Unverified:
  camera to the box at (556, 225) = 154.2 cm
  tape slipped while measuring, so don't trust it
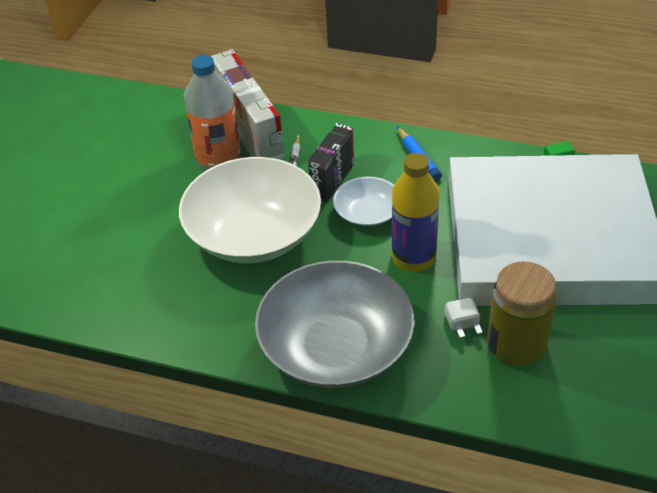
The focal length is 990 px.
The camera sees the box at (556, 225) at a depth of 126.4 cm.
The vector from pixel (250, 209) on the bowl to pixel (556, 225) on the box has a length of 41.3 cm.
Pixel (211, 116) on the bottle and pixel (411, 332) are 42.4 cm apart.
